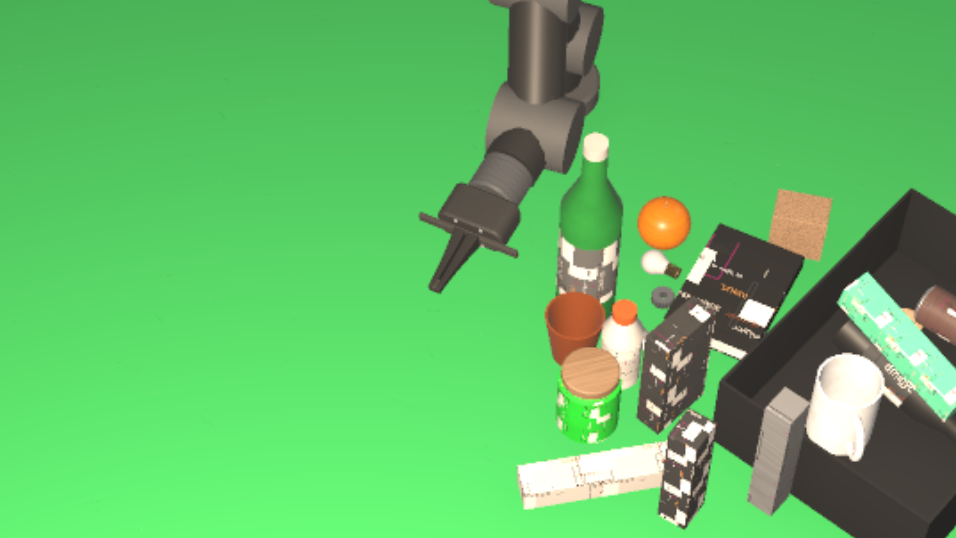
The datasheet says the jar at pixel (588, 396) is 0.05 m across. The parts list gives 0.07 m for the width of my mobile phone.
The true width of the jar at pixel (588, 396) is 0.05 m.
